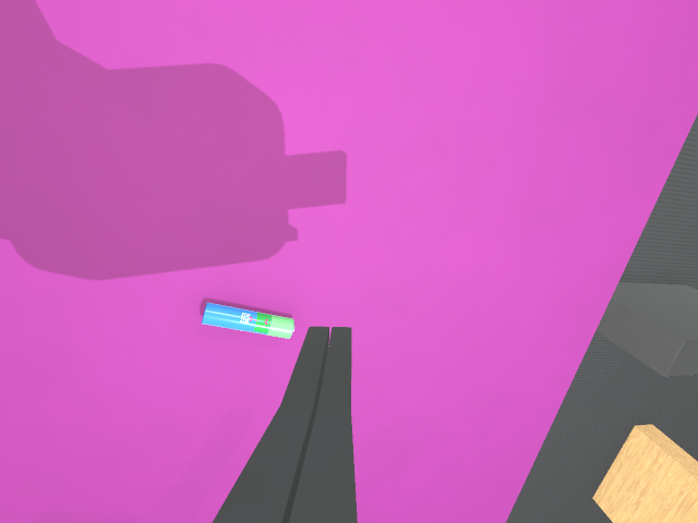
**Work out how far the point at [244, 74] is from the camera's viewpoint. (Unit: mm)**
About 144 mm

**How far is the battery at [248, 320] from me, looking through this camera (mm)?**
About 177 mm

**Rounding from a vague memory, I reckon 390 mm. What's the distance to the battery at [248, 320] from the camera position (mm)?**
About 177 mm

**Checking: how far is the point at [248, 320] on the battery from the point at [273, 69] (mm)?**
About 113 mm

